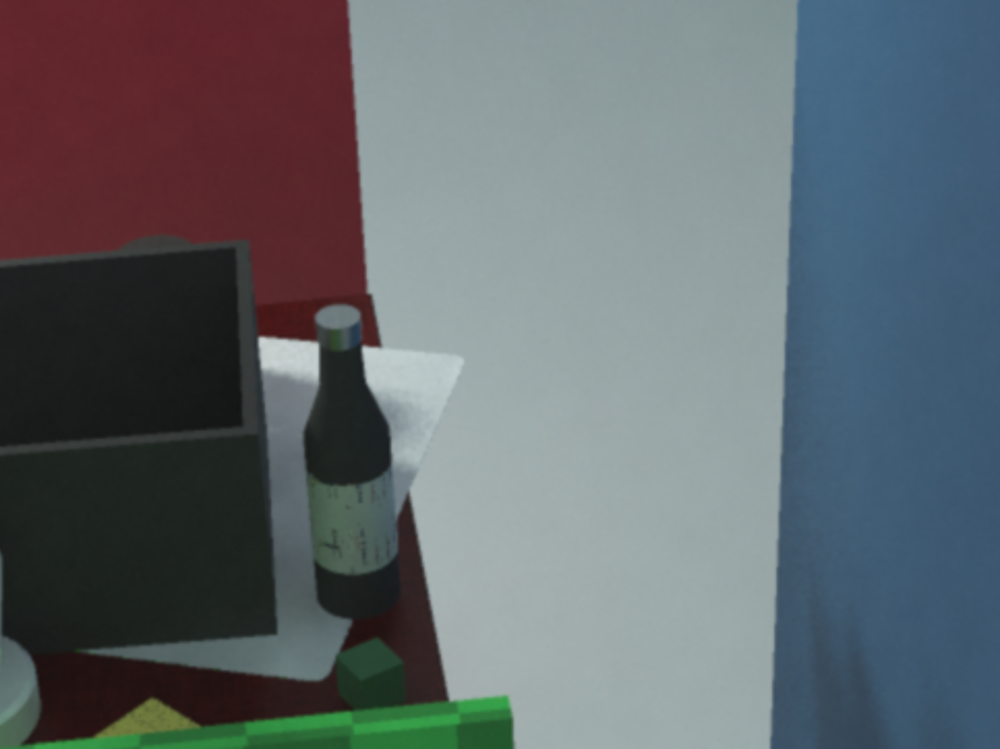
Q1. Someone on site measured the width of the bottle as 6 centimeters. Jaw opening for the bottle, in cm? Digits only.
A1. 6

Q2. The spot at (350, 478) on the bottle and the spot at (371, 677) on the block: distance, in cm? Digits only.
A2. 14

